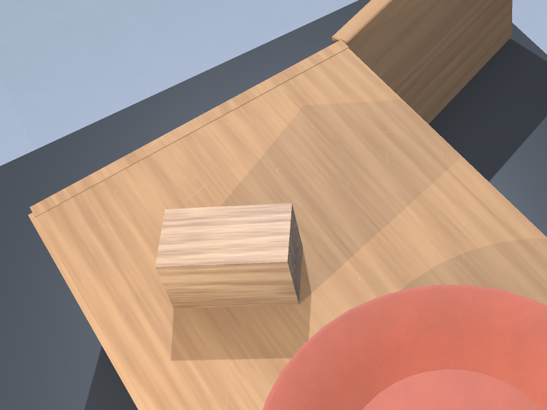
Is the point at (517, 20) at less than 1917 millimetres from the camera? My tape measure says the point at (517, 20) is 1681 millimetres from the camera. Yes
